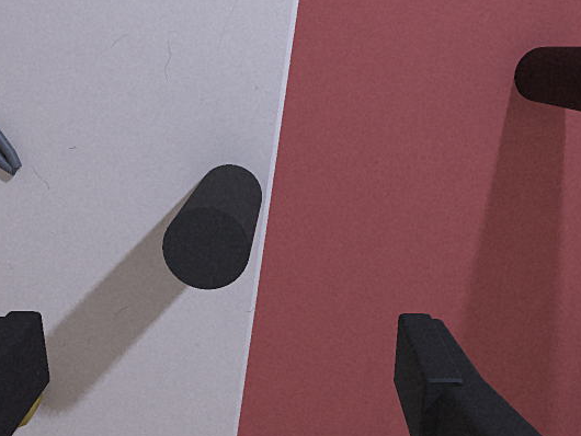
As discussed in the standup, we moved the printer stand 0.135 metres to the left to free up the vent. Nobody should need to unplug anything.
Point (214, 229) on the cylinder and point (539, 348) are 1.087 metres apart.
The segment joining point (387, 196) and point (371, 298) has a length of 0.2 metres.
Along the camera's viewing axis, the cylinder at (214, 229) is 0.183 metres out.
